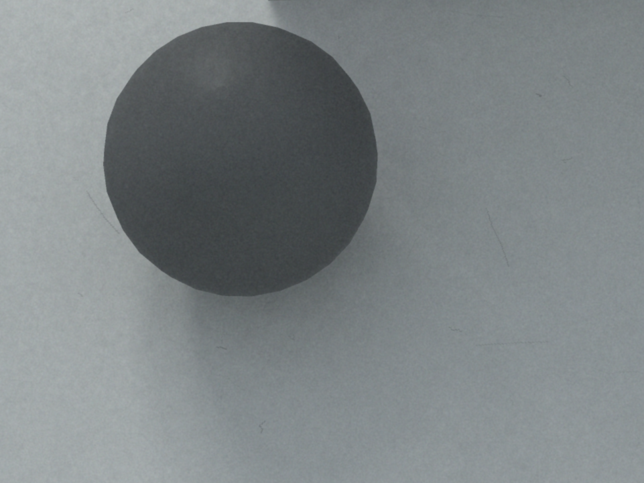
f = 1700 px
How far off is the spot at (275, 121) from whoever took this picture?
0.326 m
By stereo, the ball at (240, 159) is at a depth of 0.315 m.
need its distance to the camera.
0.315 m
